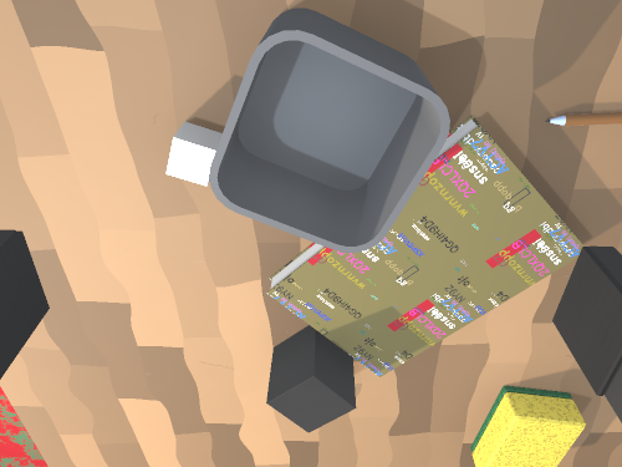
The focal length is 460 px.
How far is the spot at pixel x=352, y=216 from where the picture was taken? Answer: Estimated at 28.7 centimetres.
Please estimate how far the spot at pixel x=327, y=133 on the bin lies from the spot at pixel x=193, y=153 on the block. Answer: It's about 8.5 centimetres.
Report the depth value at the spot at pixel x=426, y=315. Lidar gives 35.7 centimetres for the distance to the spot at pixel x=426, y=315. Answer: Using the given value, 35.7 centimetres.
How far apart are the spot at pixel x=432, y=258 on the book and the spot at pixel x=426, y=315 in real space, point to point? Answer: It comes to 5.5 centimetres.
